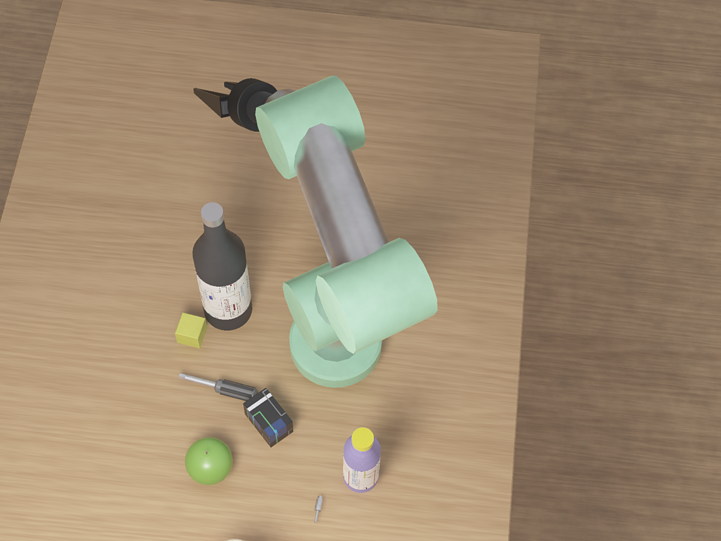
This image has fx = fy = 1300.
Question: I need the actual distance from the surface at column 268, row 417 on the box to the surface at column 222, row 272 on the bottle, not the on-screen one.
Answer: 23 centimeters

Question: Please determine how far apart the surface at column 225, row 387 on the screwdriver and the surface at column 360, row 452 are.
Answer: 27 centimeters

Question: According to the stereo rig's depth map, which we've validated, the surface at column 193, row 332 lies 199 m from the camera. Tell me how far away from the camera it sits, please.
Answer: Roughly 199 centimeters. The 199 m figure must have the wrong number or unit.

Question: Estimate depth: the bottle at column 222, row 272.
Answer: 187 centimeters

